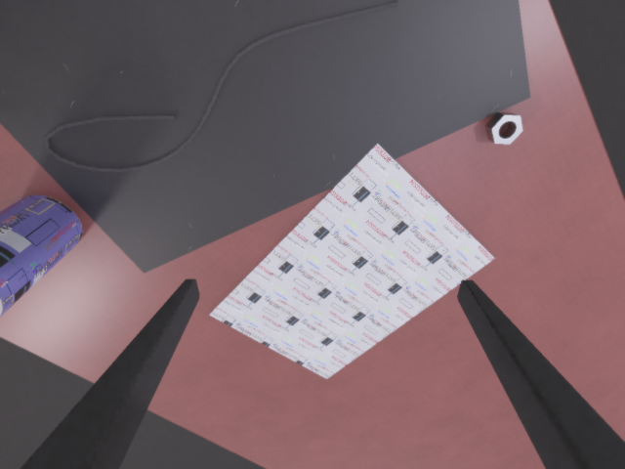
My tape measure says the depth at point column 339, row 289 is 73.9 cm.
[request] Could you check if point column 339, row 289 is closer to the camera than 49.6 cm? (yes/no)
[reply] No.
